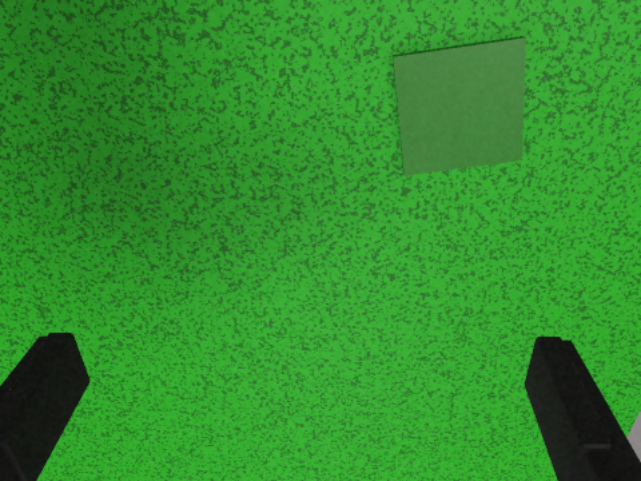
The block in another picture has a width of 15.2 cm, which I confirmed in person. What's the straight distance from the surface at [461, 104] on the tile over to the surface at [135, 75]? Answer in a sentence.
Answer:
They're about 18.5 cm apart.
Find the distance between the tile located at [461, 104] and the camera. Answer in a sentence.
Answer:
The depth is 30.3 cm.
